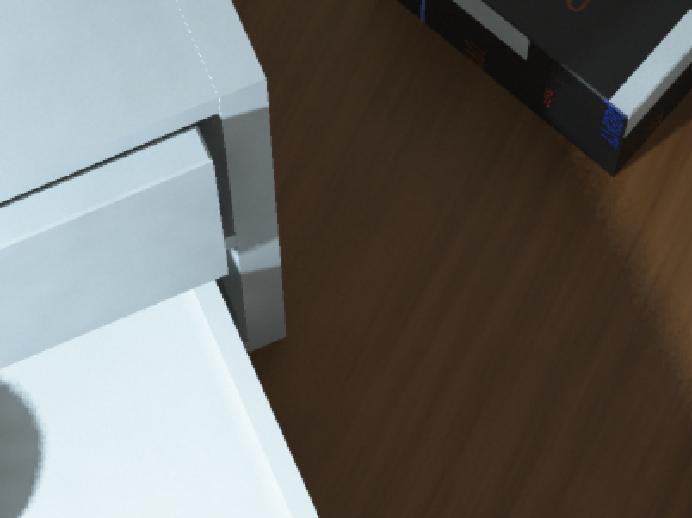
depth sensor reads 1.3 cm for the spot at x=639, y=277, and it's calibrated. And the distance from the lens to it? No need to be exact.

Roughly 1.32 meters. The 1.3 cm figure must have the wrong number or unit.

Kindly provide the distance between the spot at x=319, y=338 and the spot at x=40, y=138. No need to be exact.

0.32 meters

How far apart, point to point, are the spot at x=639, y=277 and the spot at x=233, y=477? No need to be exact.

0.17 meters

